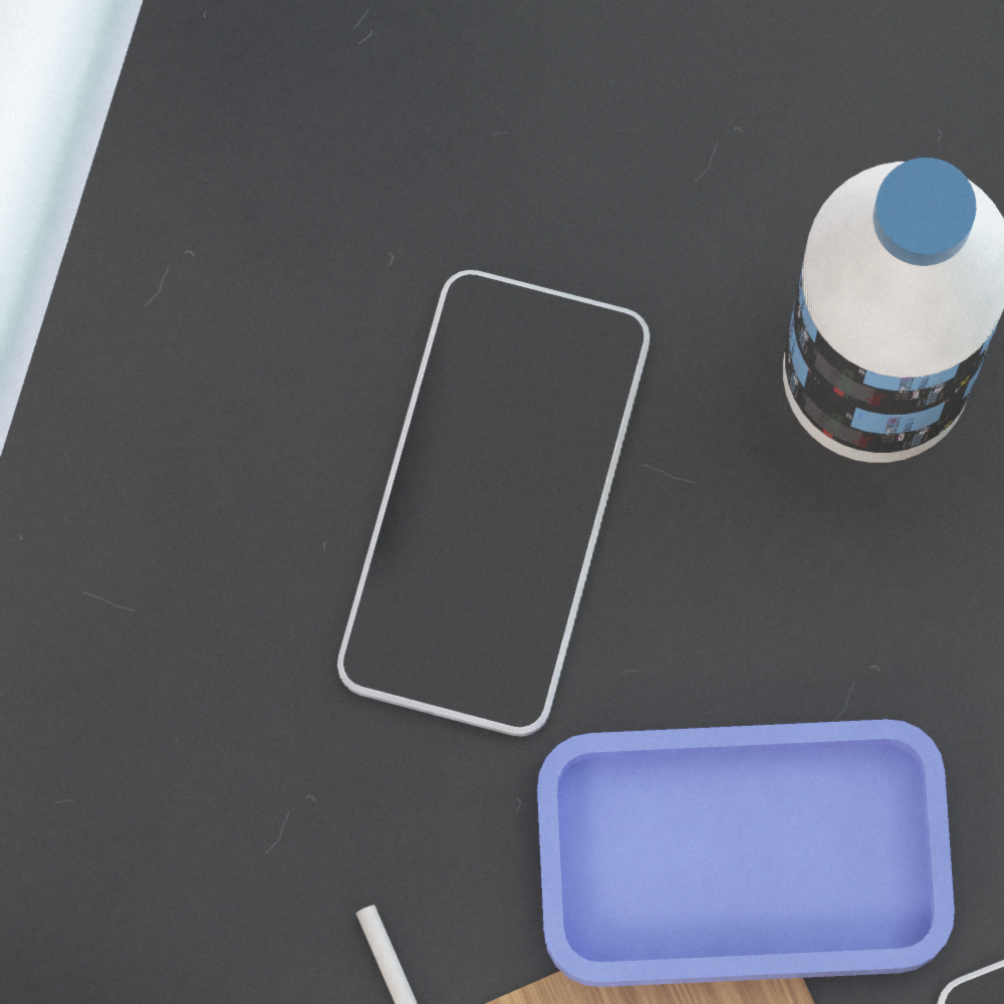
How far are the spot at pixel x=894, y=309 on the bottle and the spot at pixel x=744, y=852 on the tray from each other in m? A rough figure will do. Straight-line distance, the spot at pixel x=894, y=309 on the bottle to the spot at pixel x=744, y=852 on the tray: 0.2 meters.
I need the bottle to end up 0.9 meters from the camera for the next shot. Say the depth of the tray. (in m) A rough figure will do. The distance from the camera to the tray is 1.4 meters.
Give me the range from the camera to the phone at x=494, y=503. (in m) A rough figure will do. Relative to the camera, the phone at x=494, y=503 sits at a depth of 1.4 meters.
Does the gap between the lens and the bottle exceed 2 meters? No.
